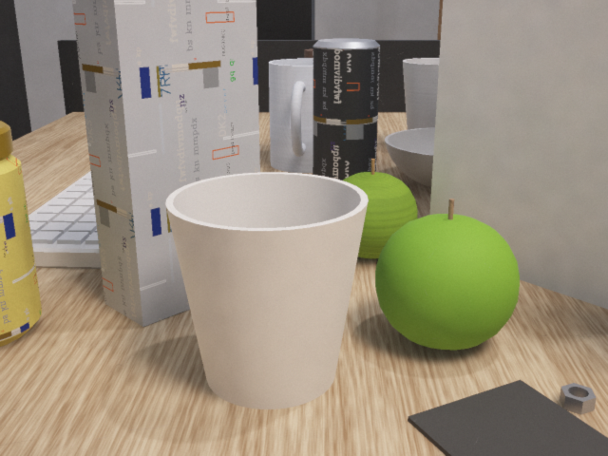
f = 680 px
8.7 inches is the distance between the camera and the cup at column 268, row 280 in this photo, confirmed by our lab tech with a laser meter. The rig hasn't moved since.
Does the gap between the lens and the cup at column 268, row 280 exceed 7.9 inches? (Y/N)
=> Y
